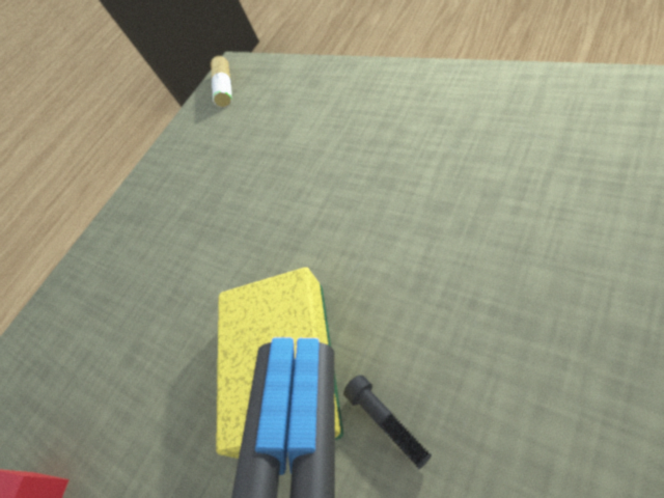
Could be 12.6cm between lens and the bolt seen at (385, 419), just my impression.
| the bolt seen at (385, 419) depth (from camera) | 21.6cm |
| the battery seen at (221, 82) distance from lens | 42.2cm |
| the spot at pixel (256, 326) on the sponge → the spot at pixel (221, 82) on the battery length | 28.1cm |
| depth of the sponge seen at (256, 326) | 25cm |
